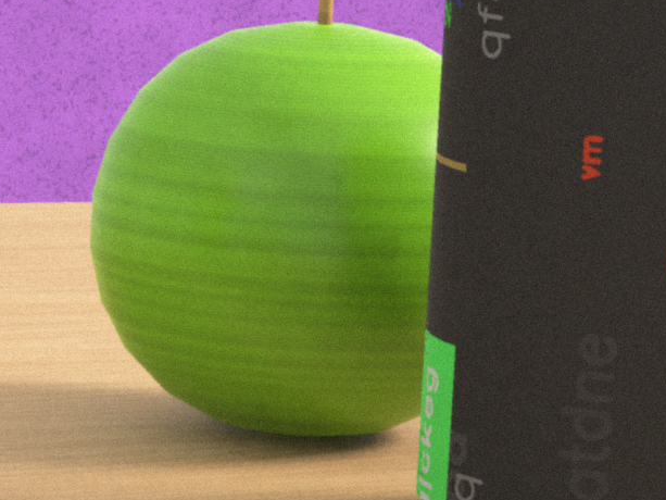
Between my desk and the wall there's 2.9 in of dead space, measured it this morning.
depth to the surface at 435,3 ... 145.3 in
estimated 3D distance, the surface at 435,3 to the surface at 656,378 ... 122.2 in
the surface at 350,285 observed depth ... 26.5 in
